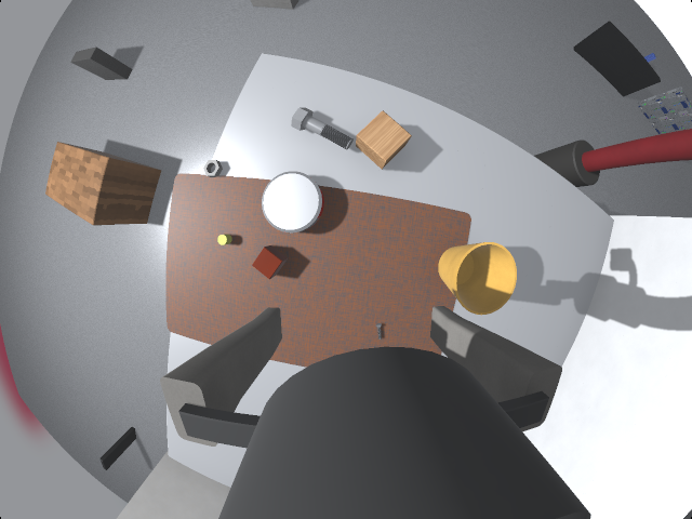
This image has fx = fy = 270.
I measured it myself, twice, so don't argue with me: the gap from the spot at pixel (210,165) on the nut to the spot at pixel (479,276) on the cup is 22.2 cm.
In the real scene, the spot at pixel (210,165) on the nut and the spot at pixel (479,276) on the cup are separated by 22.2 cm, point to point.
